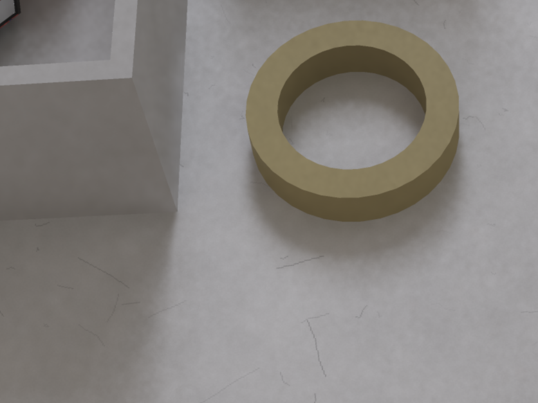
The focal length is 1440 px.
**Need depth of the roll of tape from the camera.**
27.7 inches

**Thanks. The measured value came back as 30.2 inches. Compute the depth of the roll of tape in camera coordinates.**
30.2 inches

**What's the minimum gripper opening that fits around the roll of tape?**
4.6 inches

